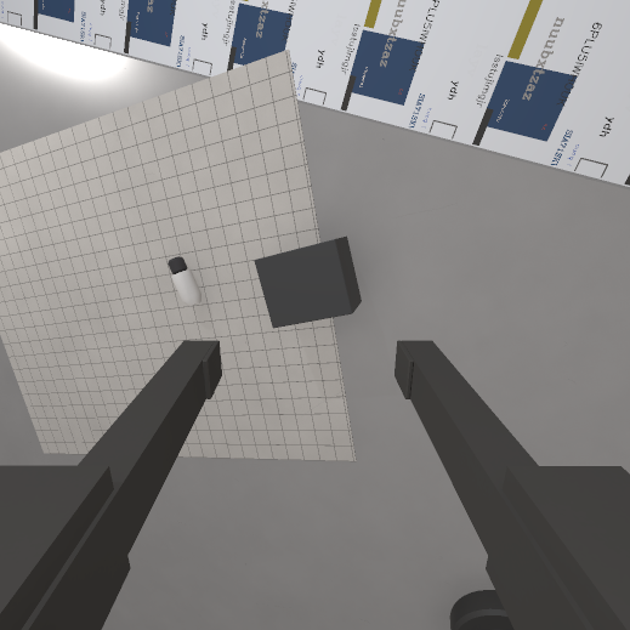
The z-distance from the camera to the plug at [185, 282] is 32.7 centimeters.
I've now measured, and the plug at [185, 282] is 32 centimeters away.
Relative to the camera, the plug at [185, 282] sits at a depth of 32 centimeters.
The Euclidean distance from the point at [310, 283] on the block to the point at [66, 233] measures 26.9 centimeters.
